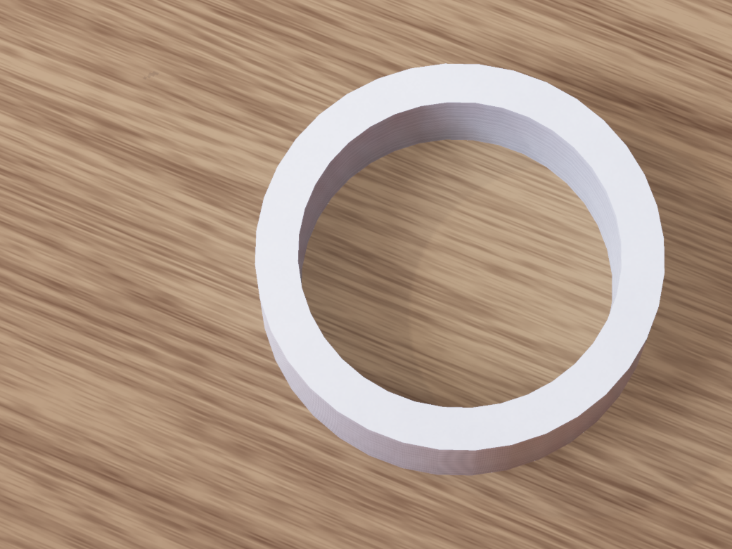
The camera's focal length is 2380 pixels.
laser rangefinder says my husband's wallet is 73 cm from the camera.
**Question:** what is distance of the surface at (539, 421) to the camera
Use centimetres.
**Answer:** 54.5

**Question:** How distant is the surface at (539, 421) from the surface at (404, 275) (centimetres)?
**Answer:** 5.8

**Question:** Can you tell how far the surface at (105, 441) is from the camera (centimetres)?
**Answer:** 56.9

